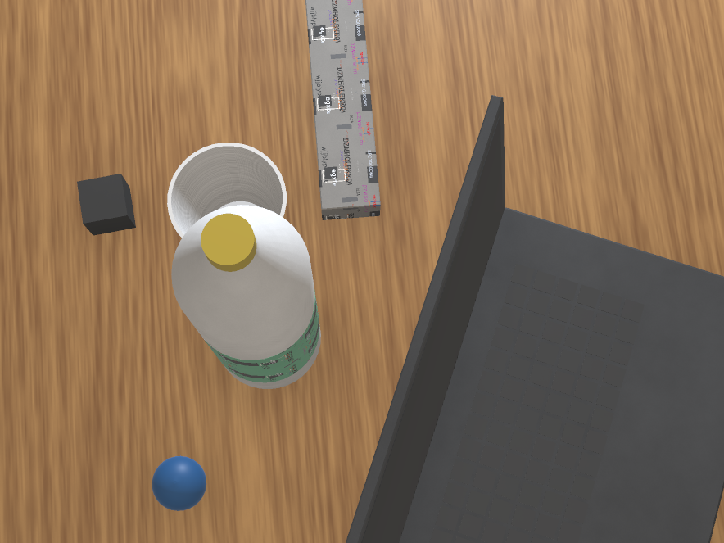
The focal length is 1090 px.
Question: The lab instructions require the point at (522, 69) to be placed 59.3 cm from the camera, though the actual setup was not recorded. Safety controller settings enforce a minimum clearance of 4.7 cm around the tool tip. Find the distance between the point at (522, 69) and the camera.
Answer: 96.9 cm.

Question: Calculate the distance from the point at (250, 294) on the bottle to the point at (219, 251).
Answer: 4.7 cm.

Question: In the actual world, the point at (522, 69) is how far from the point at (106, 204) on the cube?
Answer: 38.2 cm.

